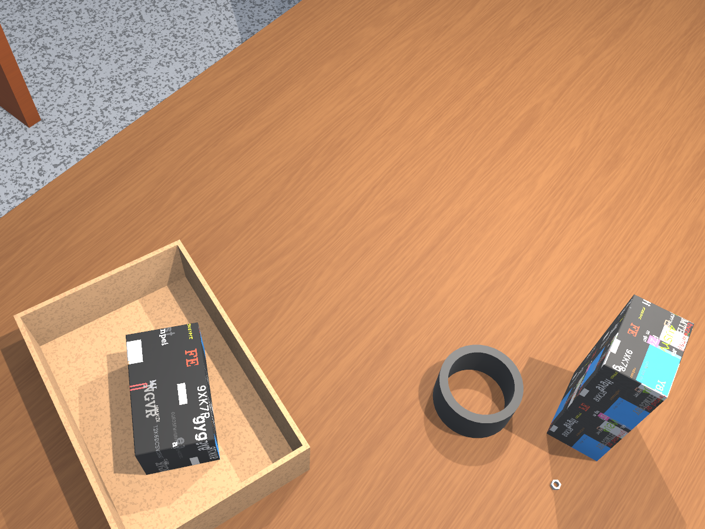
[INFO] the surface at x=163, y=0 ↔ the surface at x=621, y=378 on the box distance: 234 cm
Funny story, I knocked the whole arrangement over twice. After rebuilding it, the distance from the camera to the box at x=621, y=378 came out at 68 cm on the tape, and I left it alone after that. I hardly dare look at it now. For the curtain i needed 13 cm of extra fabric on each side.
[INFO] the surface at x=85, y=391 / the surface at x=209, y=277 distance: 20 cm
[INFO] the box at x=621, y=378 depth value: 68 cm
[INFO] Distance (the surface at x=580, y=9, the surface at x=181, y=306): 88 cm
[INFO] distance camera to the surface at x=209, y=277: 93 cm
